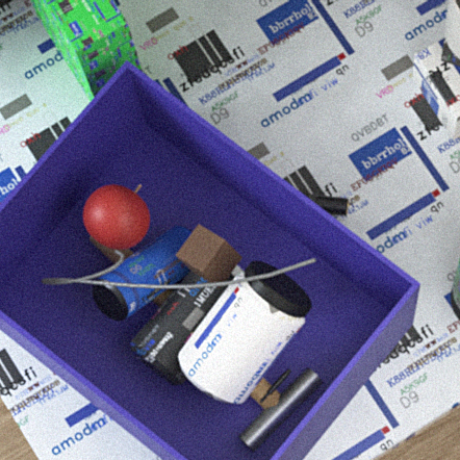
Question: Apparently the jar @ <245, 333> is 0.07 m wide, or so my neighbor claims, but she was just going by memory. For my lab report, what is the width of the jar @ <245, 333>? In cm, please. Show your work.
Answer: Distance ≈ 168.1 cm
Edge pixels: (212, 309), (277, 357)
Apparent size = √((277 − 212)² + (357 − 309)²) = 81 px
Focal length ≈ 1590 px
Actual size = distance × apparent size ÷ focal length = 168.1 × 81 ÷ 1590 = 8.6 cm
